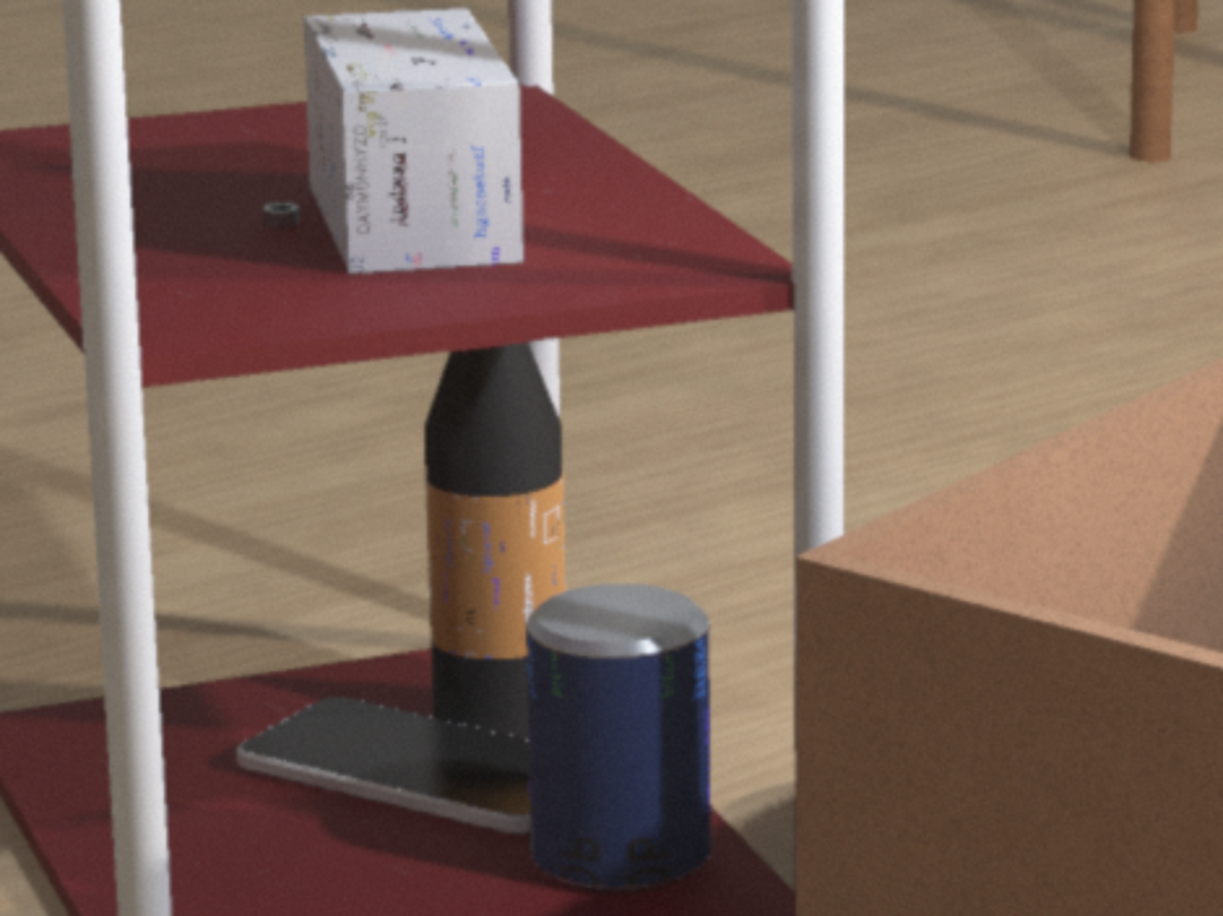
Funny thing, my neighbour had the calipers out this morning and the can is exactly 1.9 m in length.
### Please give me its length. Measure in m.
About 0.12 m, going by the photo. Is 1.9 m a typo?

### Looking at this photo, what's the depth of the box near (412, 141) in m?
1.6 m

